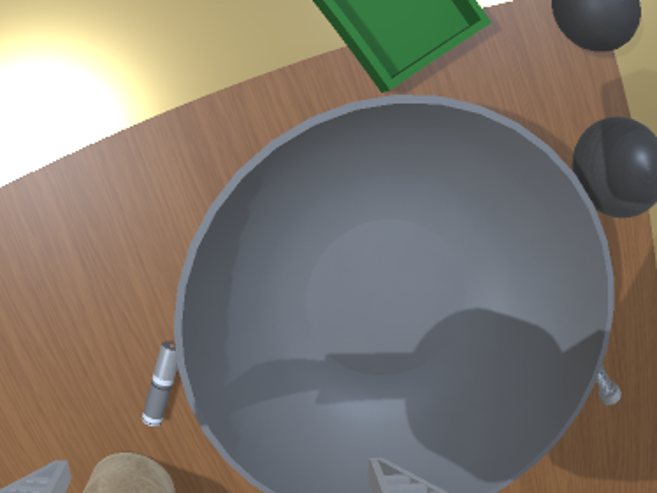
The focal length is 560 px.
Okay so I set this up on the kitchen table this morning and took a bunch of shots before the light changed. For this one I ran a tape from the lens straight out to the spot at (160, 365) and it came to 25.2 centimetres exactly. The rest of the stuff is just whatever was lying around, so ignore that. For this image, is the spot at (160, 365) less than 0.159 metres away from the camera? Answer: No.
